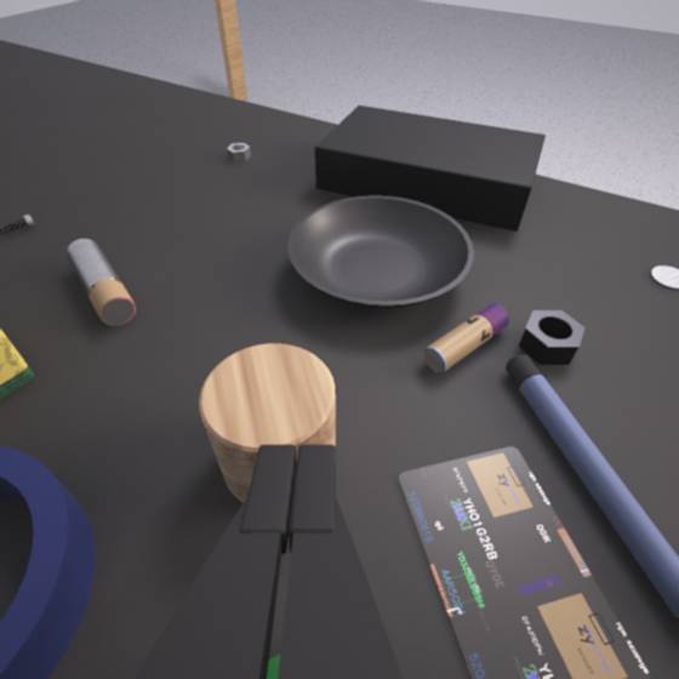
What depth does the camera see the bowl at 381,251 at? 29.1 cm from the camera.
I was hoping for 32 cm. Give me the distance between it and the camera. It's roughly 29.1 cm from the lens.
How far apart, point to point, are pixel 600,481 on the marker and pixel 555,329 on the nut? I get 8.8 cm.
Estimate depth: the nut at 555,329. The camera is 24.1 cm from the nut at 555,329.
